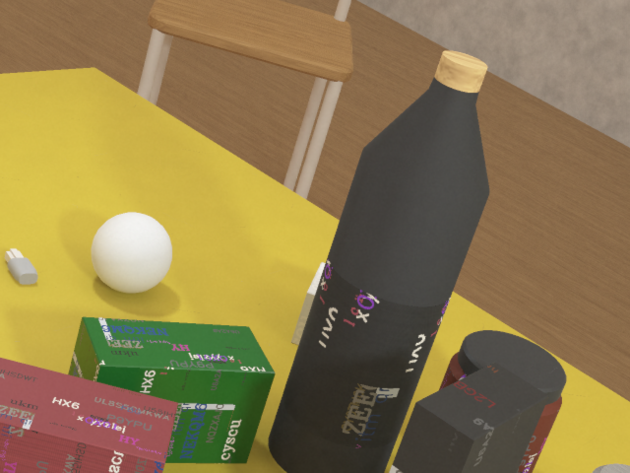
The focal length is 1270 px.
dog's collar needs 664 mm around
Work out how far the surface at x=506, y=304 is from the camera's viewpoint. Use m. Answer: Roughly 2.943m.
